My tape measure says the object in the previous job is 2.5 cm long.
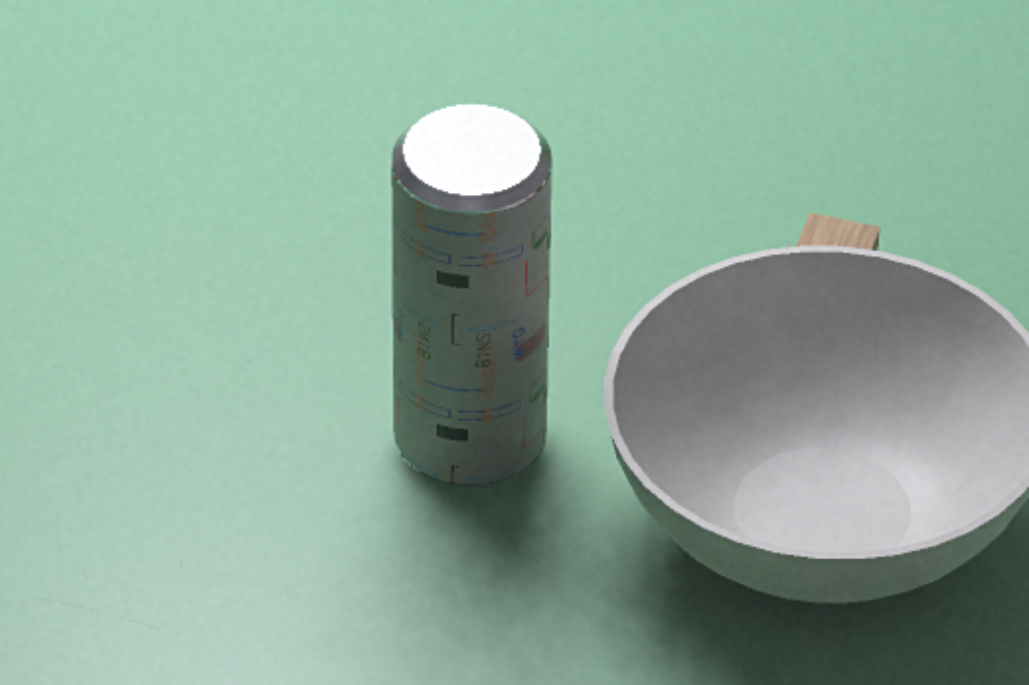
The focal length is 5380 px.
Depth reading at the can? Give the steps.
True size ≈ 5.2 cm
Opposite edges: (394, 295), (548, 295)
Apparent size = 548 - 394 = 154 px
Depth = focal length · true size / apparent size = 5380 · 5.2 / 154 = 181.7 cm
